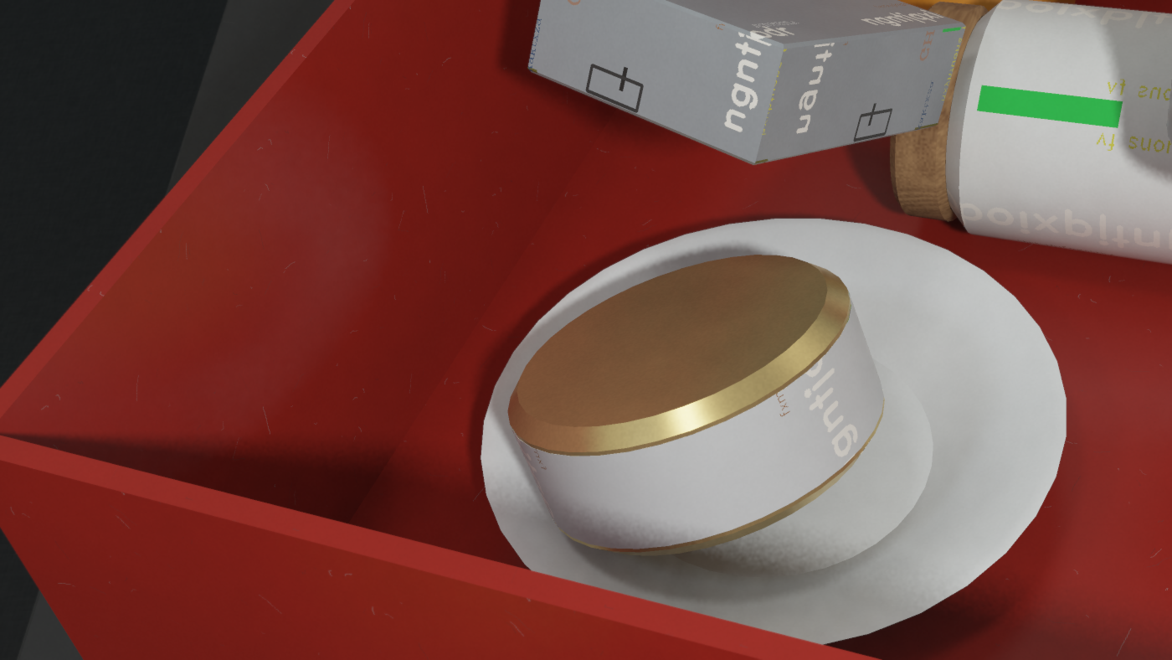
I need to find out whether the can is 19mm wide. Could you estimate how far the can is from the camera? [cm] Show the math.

Real size ≈ 8.2 cm
Endpoints: (532, 473), (865, 340)
Size in the image = √((865 − 532)² + (473 − 340)²) = 359 px
Focal length ≈ 1760 px
Depth = focal length × real size ÷ size in the image = 1760 × 8.2 ÷ 359 = 40.2 cm
